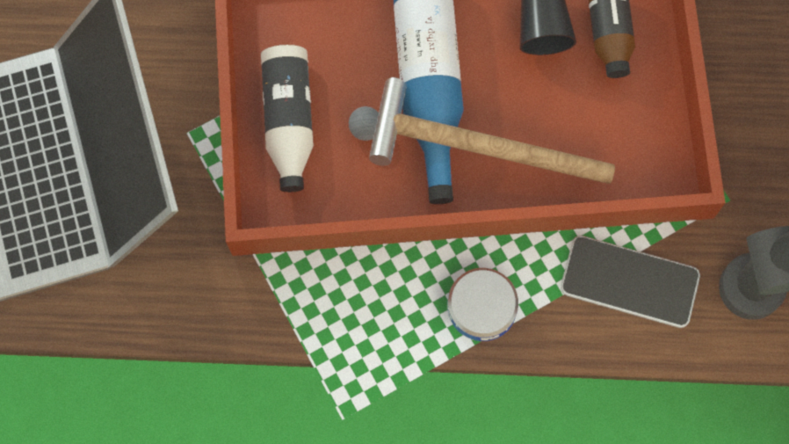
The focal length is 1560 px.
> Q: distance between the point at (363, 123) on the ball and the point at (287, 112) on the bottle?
Approx. 0.1 m.
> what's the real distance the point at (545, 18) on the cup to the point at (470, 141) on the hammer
Approx. 0.19 m.
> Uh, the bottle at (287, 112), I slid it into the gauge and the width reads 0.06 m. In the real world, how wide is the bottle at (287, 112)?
0.06 m.
